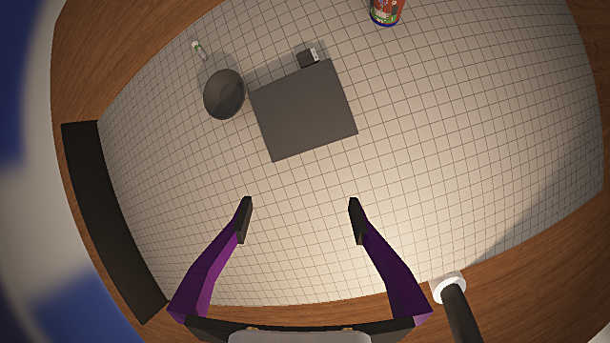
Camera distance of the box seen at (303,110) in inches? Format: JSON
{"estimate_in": 16.1}
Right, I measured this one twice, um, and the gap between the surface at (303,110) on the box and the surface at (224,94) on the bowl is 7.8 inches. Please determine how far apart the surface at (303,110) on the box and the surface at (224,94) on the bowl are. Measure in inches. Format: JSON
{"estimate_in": 7.8}
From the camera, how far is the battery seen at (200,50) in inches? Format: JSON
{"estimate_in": 17.6}
